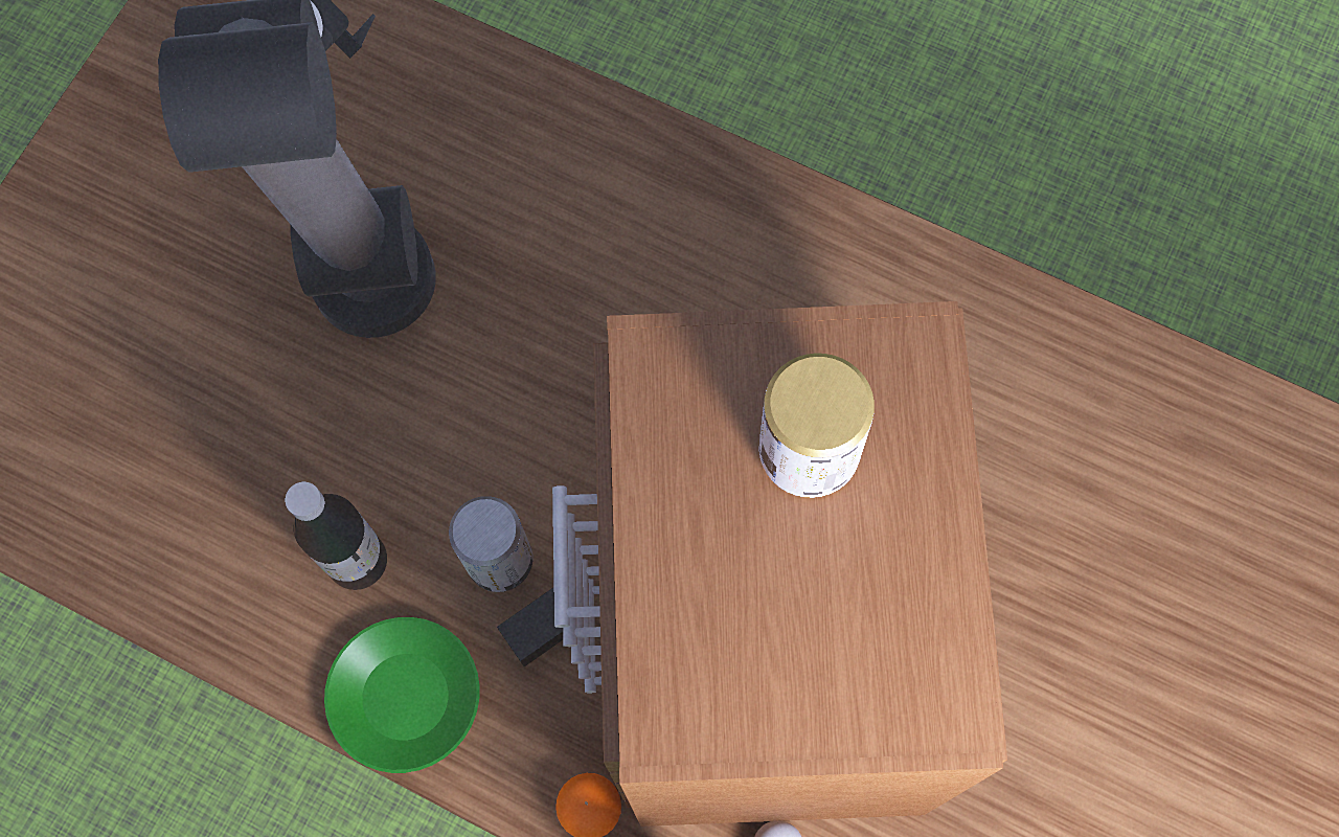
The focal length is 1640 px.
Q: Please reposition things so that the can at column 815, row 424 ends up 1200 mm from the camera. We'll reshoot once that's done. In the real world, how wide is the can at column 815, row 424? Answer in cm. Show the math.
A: Depth: about 109.3 cm
Edges: (763, 415), (866, 435)
Size in the image = sqrt((866 - 763)^2 + (435 - 415)^2) = 105 px
True size = depth * size in the image / focal length = 109.3 * 105 / 1640 = 7.0 cm
